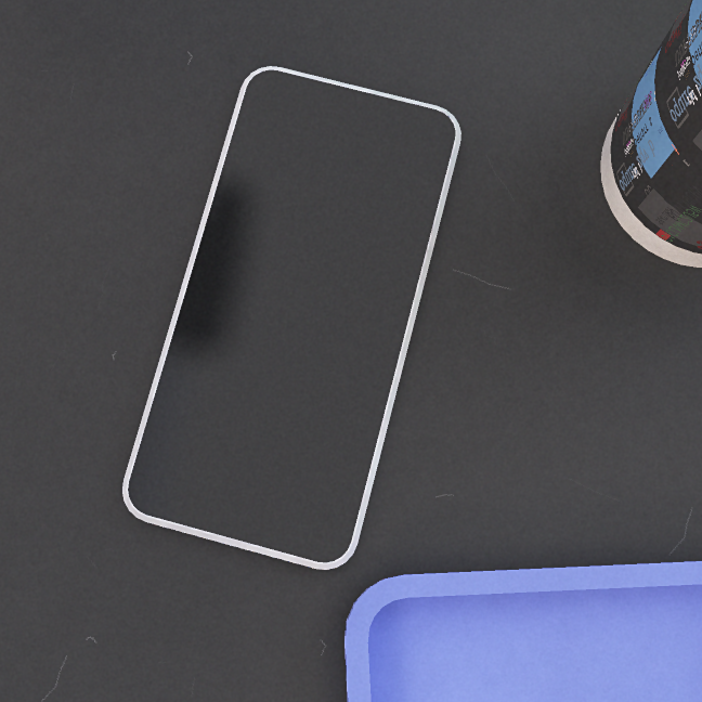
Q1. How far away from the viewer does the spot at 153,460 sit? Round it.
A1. The depth of the spot at 153,460 is 0.38 metres.

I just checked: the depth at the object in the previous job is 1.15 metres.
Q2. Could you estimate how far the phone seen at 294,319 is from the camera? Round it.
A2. The depth at the phone seen at 294,319 is 0.39 metres.

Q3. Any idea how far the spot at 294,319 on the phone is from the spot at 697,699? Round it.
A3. In the real scene, the spot at 294,319 on the phone and the spot at 697,699 are separated by 0.16 metres, point to point.

